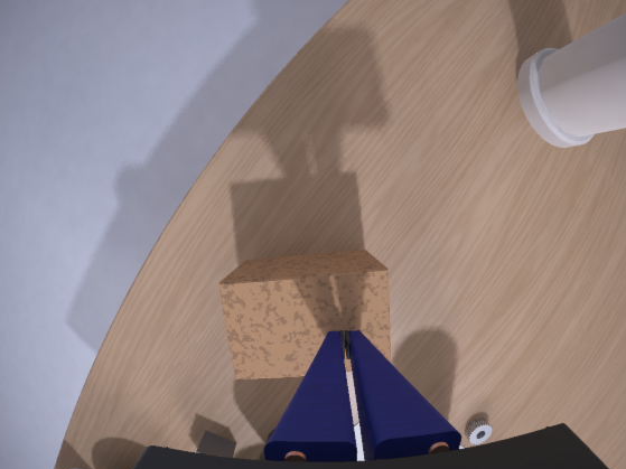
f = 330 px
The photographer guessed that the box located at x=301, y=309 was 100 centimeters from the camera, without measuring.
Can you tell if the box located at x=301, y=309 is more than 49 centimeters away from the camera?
no
